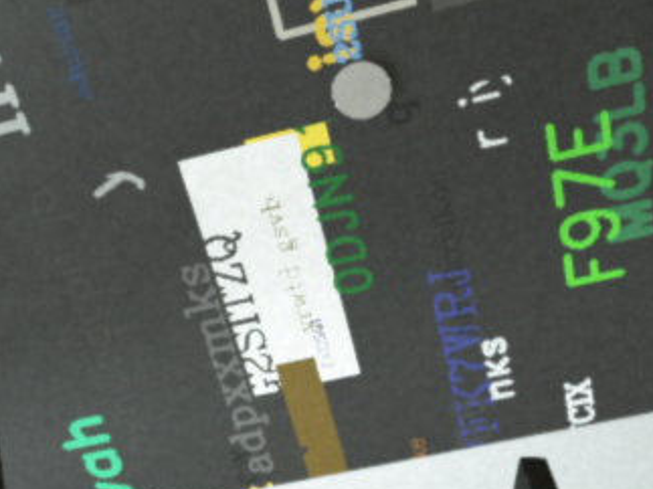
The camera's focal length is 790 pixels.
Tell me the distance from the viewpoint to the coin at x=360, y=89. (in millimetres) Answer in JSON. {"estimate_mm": 256}
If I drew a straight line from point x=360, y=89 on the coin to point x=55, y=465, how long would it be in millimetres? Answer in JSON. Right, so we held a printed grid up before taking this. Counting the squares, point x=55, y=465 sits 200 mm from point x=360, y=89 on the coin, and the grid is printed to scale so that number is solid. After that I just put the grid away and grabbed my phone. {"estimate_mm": 200}
